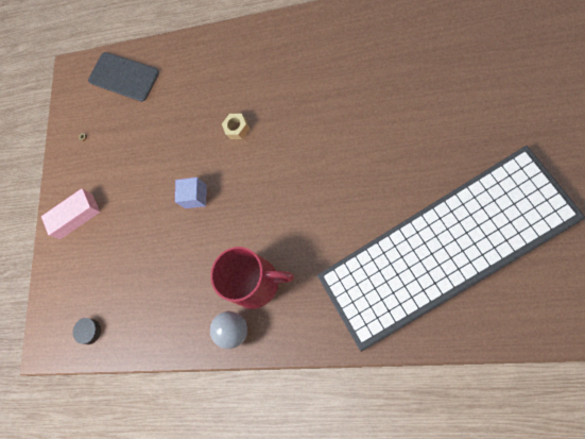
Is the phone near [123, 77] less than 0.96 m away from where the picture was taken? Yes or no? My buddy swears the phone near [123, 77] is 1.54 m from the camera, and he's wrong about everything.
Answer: no
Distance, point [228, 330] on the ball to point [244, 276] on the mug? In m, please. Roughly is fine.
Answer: 0.1
